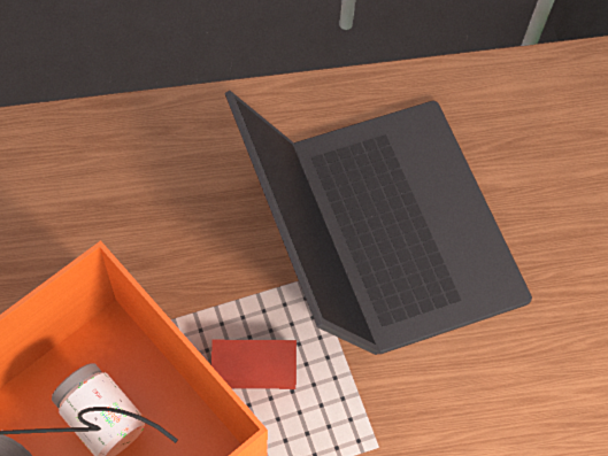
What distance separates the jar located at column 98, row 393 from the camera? approx. 4.2 feet
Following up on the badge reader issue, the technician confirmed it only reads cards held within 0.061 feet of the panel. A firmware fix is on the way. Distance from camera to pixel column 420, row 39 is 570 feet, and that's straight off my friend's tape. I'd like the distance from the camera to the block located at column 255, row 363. approx. 4.5 feet
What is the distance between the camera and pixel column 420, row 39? About 7.9 feet, going by the photo. Is 570 feet a typo?
